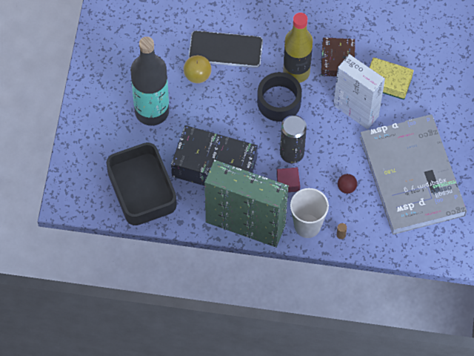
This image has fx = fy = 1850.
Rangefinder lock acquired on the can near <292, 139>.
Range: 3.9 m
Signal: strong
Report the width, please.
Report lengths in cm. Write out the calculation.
Distance = 390.0 cm (given)
Opposite edges: (281, 138), (305, 140)
Size in pixels = sqrt((305 - 281)**2 + (140 - 138)**2) = 24 px
Actual size = distance * size in pixels / focal length = 390.0 * 24 / 1850 = 5.1 cm
